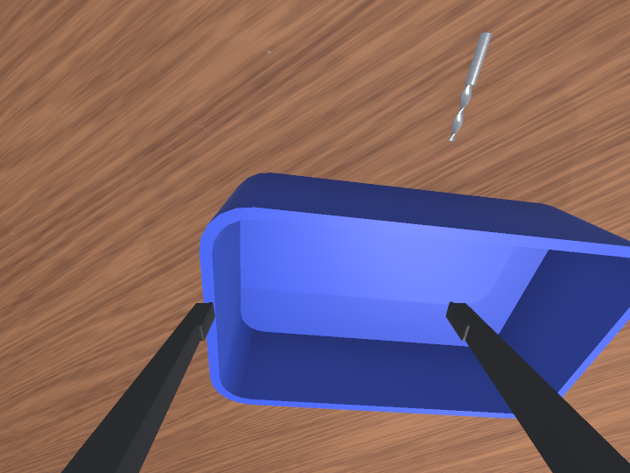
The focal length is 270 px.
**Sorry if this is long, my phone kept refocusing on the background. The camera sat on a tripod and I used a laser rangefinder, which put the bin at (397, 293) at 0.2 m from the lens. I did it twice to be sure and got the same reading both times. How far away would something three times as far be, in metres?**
0.6 m

